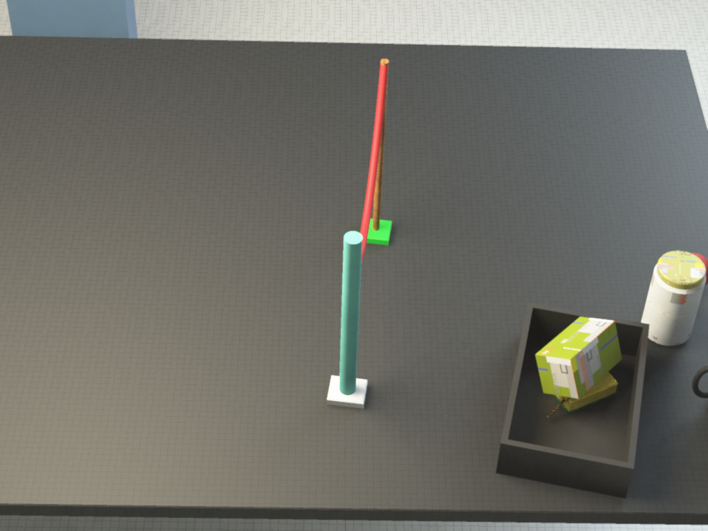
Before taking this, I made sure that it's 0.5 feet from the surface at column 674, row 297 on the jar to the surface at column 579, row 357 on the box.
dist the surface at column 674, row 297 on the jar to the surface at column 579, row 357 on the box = 0.5 feet.
